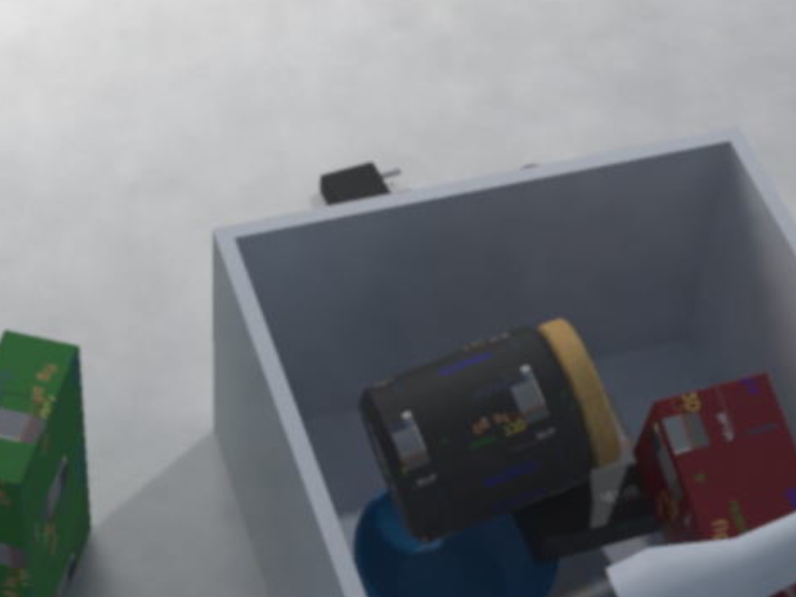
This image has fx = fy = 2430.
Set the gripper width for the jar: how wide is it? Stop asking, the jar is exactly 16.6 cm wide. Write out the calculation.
Actual size = 16.6 cm (as stated)
No estimate is needed, so the answer is 16.6 cm.
